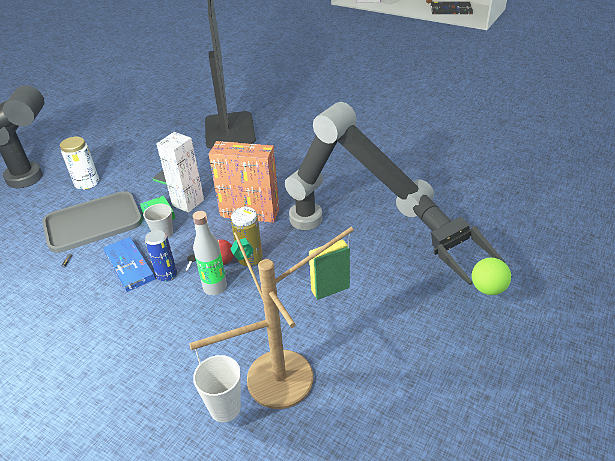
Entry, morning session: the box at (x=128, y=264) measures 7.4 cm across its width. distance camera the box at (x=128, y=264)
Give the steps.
Actual size = 7.4 cm, as given
Endpoints: (115, 270), (142, 256)
Apparent size = sqrt((142 - 115)^2 + (270 - 256)^2) = 30 px
Focal length ≈ 550 px
Distance from the camera = focal length * actual size / apparent size = 550 * 7.4 / 30 = 135.7 cm
